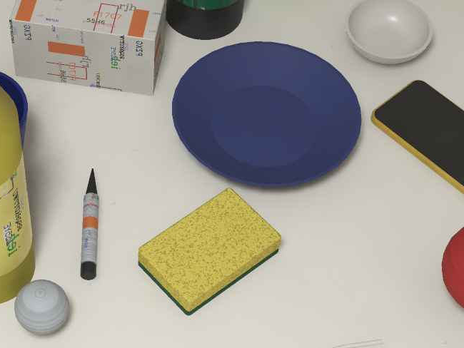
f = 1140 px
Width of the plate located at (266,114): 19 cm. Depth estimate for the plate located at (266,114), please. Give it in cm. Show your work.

Physical span ≈ 19.0 cm, as given
Opposite edges: (172, 114), (360, 114)
Apparent span = 360 − 172 = 188 px
Depth = focal length × physical span ÷ apparent span = 1140 × 19.0 ÷ 188 = 115.2 cm
